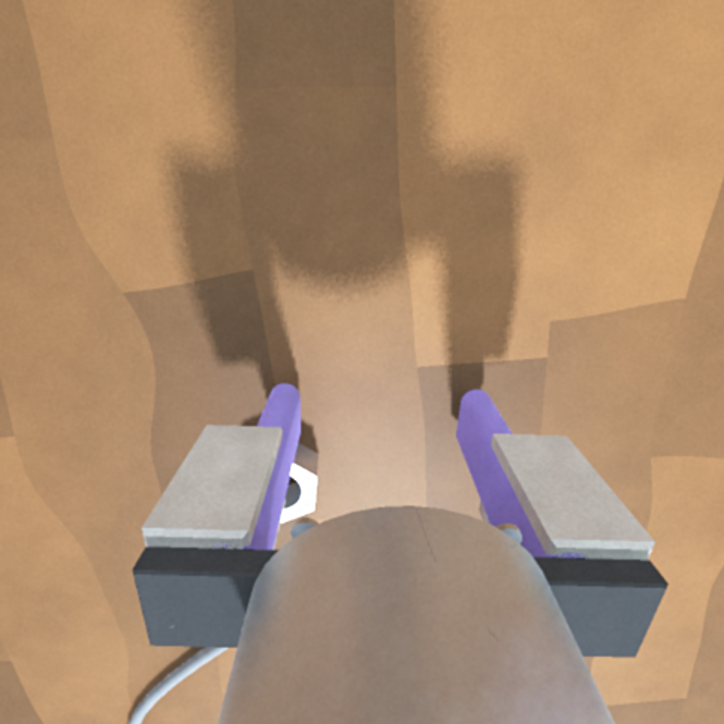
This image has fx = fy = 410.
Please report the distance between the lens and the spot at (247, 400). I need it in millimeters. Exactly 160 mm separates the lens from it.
160 mm.

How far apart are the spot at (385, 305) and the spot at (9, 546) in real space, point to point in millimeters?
About 199 mm.

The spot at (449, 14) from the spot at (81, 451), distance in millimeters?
About 201 mm.

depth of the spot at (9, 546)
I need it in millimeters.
About 183 mm.

